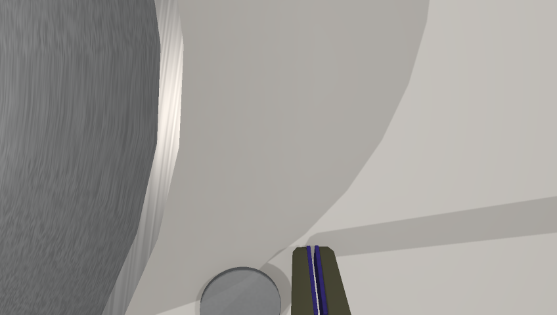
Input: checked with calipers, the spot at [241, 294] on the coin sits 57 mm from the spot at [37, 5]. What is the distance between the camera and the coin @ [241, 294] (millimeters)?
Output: Depth: 77 mm.
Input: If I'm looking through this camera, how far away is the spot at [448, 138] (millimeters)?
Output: The camera is 80 mm from the spot at [448, 138].
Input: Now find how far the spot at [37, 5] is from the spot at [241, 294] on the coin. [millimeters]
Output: Straight line: 57 mm.
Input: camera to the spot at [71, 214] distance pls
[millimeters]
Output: Depth: 58 mm.
